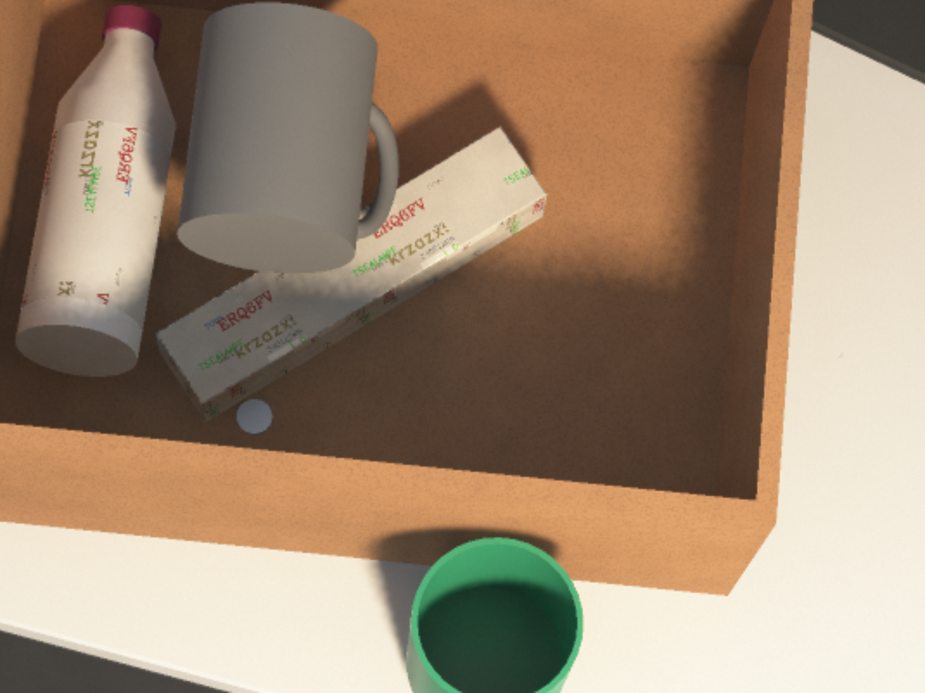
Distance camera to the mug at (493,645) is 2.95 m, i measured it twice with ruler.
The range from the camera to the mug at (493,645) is 2.95 m.
